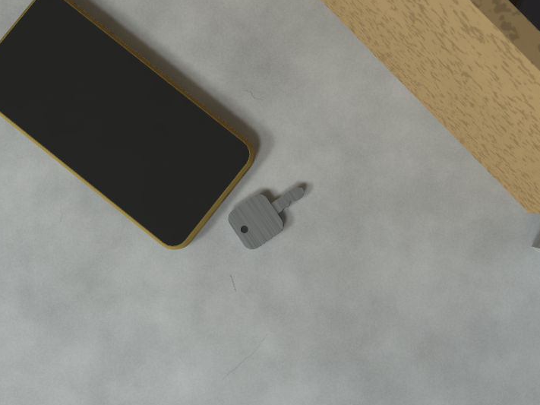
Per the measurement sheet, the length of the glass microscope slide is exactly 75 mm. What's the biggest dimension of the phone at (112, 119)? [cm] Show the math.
Distance from the camera ≈ 41.8 cm
Opposite edges: (5, 33), (220, 205)
Apparent size = √((220 - 5)² + (205 - 33)²) = 275 px
Focal length ≈ 790 px
Actual size = distance from the camera × apparent size / focal length = 41.8 × 275 / 790 = 14.6 cm
